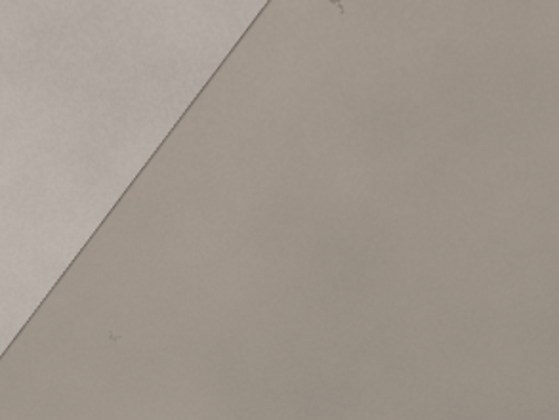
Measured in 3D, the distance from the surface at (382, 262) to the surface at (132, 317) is 5 cm.
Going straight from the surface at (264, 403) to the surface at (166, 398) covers 2 cm.
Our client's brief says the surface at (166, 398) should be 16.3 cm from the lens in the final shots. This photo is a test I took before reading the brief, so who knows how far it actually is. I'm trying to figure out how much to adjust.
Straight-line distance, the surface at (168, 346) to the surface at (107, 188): 3.5 cm.
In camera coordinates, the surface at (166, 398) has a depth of 16.7 cm.
